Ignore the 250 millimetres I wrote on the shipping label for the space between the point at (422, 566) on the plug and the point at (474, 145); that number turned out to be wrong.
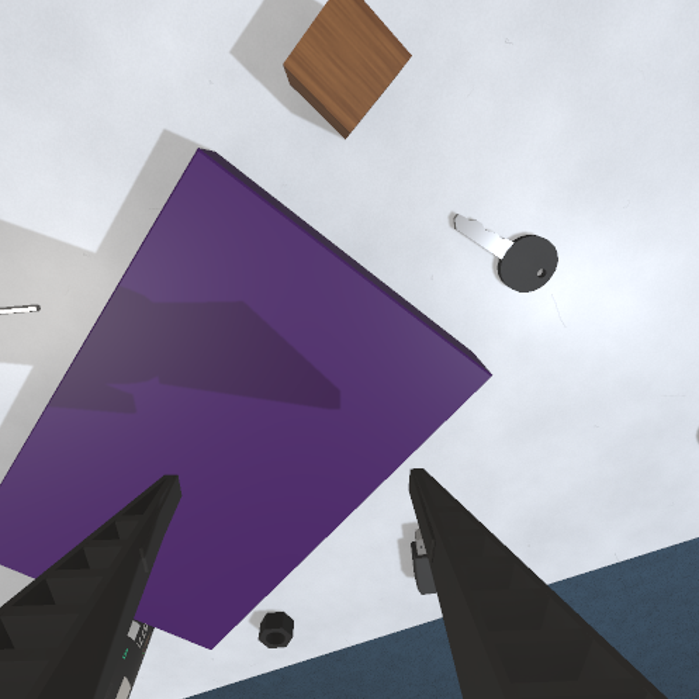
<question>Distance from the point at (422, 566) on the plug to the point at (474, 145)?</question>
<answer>218 millimetres</answer>
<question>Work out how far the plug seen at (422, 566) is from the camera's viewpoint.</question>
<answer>230 millimetres</answer>
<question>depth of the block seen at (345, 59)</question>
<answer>113 millimetres</answer>
